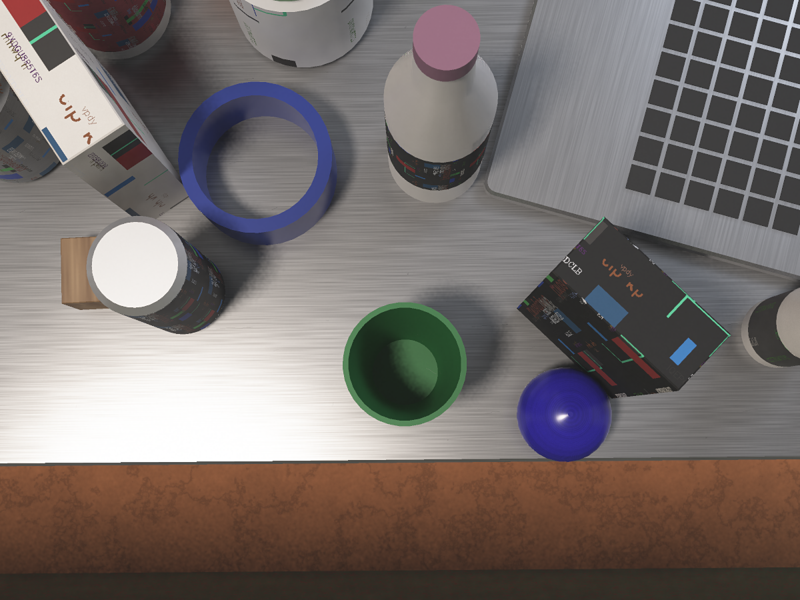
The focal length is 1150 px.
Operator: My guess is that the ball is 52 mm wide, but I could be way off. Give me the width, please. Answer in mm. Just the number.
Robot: 55
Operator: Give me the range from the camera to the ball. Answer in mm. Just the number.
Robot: 663
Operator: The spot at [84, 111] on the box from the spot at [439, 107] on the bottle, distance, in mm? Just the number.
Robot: 174
